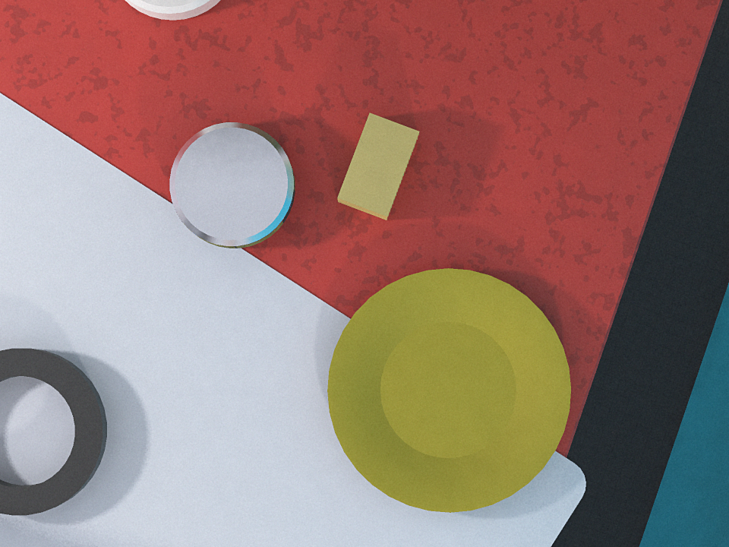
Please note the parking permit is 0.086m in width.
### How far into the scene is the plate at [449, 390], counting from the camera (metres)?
1.4m.

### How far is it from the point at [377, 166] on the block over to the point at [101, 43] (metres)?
0.2m.

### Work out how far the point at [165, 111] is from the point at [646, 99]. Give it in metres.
0.3m.

